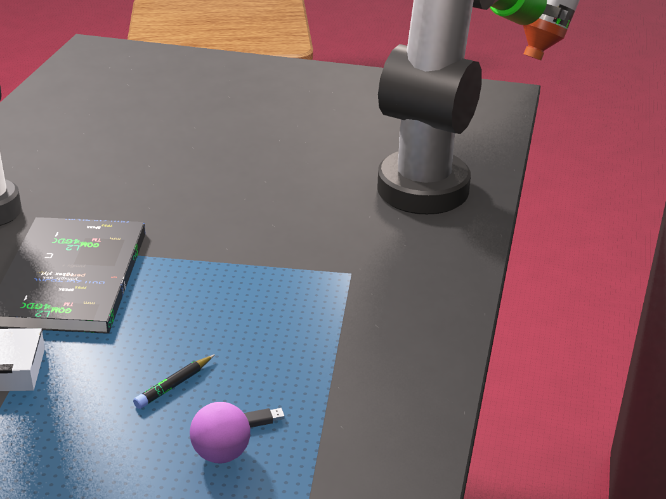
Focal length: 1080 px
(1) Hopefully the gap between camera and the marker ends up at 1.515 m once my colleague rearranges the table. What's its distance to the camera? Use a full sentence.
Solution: Along the camera's viewing axis, the marker is 1.101 m out.
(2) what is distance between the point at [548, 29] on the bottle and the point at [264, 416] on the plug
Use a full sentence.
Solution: The segment joining the point at [548, 29] on the bottle and the point at [264, 416] on the plug has a length of 0.902 m.
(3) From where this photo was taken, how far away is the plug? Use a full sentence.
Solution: The camera is separated from the plug by 1.062 m.
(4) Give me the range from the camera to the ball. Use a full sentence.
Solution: The distance between the lens and the ball is 0.988 m.
